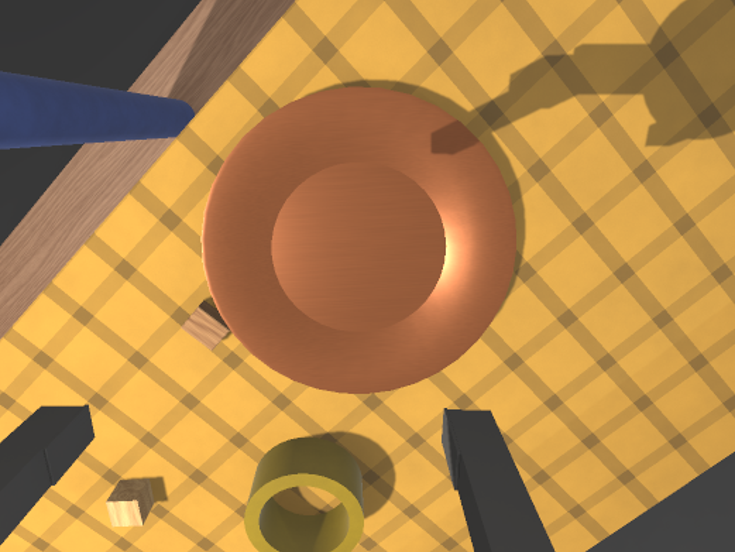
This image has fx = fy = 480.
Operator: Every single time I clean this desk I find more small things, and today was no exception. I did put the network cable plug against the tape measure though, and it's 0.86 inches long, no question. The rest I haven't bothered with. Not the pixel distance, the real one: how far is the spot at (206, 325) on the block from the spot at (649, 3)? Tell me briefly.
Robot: Close to 15.4 inches.
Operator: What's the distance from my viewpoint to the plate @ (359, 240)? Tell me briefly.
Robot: Approximately 14.7 inches.
